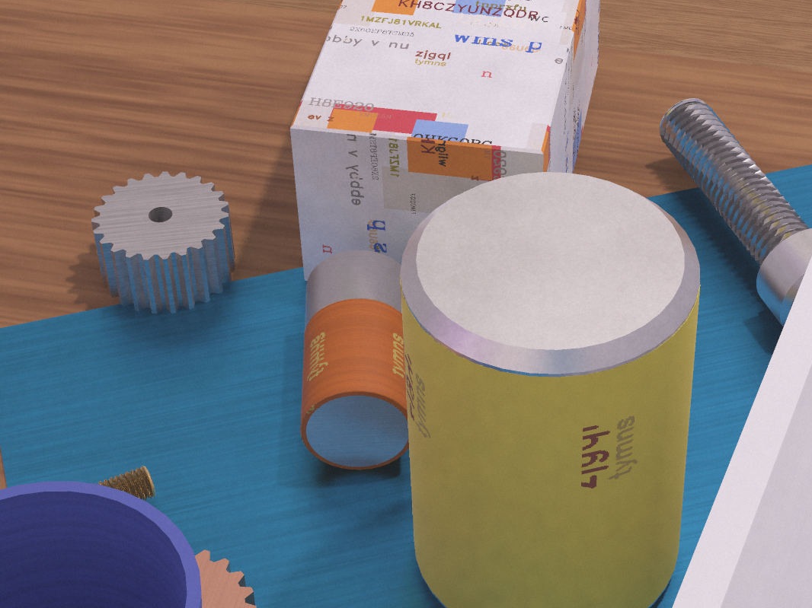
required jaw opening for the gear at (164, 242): 4.2 centimeters
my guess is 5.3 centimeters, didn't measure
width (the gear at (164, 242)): 4.2 centimeters
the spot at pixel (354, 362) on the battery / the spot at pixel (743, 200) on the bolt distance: 14.6 centimeters
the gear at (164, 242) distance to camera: 64.1 centimeters
